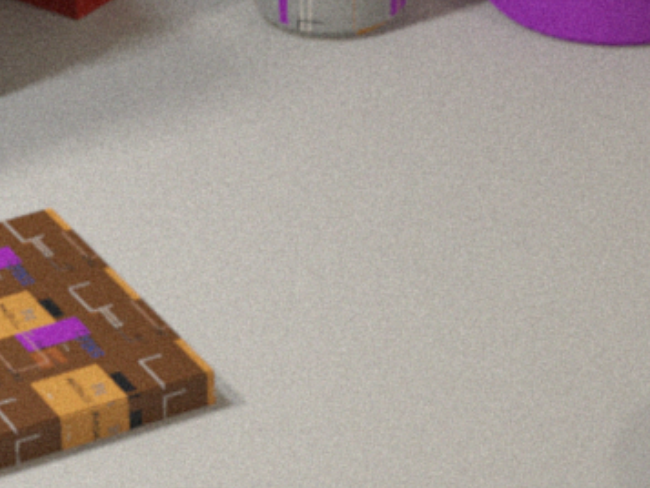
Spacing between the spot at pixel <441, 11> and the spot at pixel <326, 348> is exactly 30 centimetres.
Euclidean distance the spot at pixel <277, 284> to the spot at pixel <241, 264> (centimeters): 2
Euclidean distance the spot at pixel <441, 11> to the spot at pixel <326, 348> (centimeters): 30
